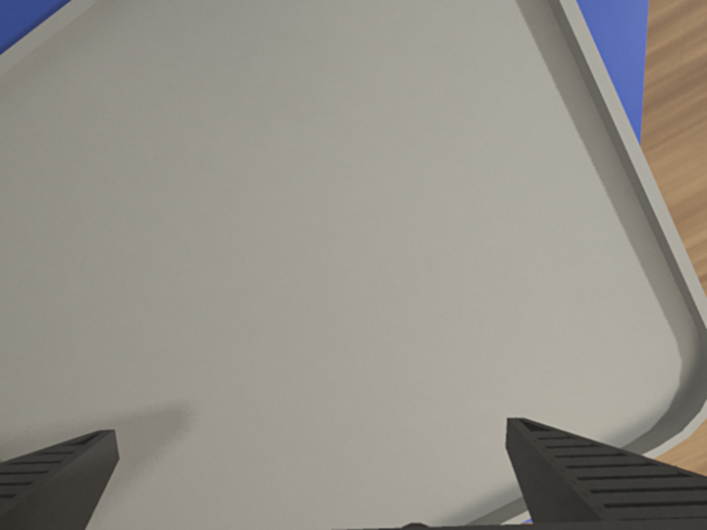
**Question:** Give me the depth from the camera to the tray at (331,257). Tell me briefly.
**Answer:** Estimated at 7.1 inches.

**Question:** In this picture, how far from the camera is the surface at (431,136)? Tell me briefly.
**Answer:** 6.6 inches.

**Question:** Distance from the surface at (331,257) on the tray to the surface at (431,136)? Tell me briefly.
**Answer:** Somewhere around 2.1 inches.

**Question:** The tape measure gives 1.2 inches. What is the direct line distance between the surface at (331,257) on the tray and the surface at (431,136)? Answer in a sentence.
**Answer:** That's given as 1.2 inches.

